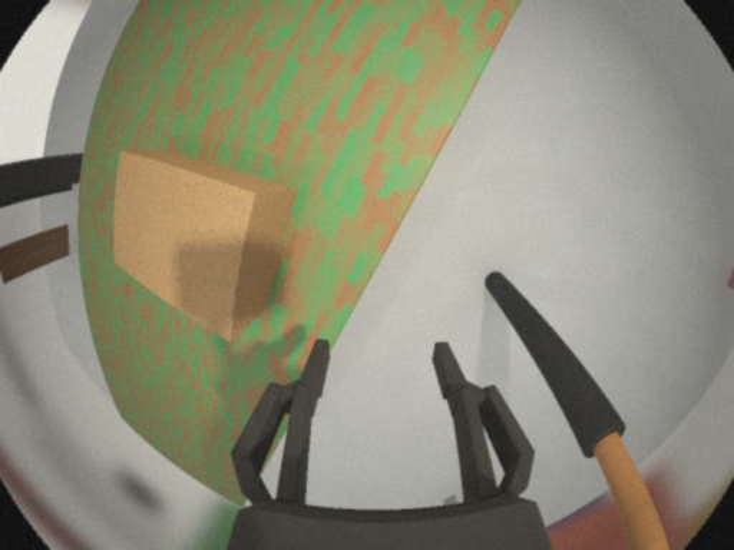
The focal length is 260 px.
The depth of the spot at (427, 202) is 91 cm.
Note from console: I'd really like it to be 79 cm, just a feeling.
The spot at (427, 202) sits 91 cm from the camera.
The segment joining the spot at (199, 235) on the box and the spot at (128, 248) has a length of 12 cm.
